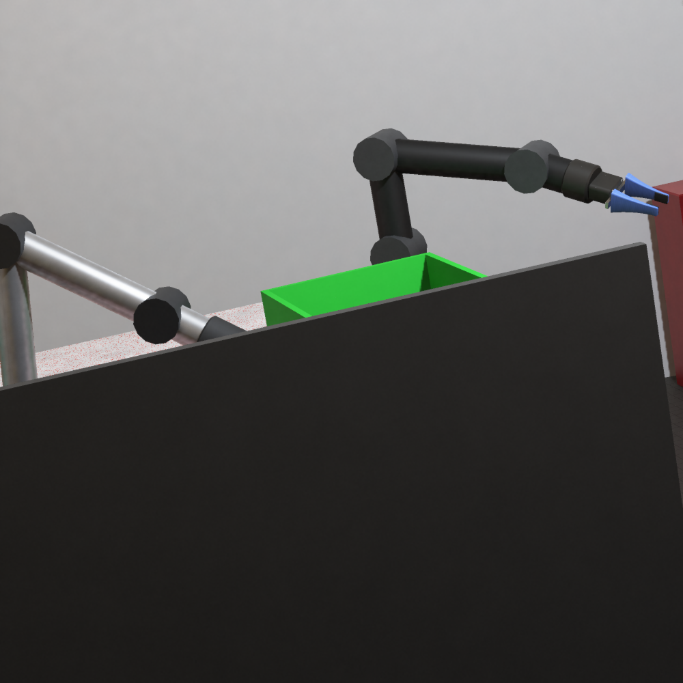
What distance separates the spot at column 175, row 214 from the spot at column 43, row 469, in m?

approx 3.2 m

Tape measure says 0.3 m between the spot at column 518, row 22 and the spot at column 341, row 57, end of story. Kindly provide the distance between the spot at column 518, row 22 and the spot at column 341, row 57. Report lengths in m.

0.3 m, as you mentioned.

